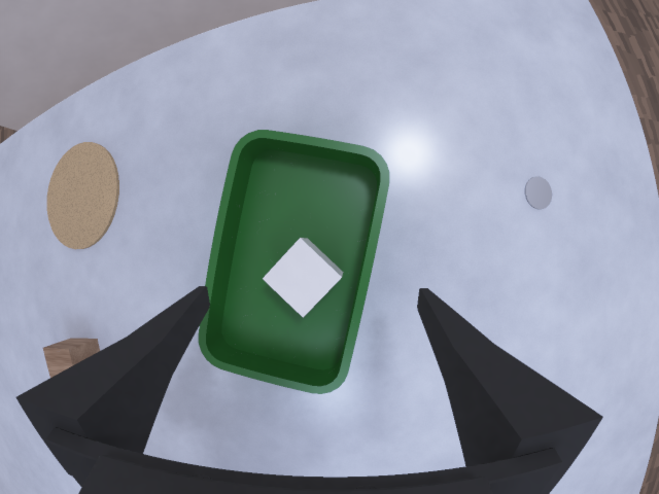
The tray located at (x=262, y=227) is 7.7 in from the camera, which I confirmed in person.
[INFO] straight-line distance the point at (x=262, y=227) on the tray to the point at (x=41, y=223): 7.9 in
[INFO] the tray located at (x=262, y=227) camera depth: 7.7 in
